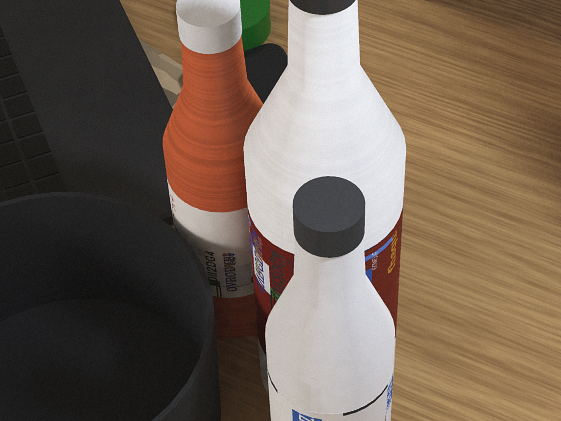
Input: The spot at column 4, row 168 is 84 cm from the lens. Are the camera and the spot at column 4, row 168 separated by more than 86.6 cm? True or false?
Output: false
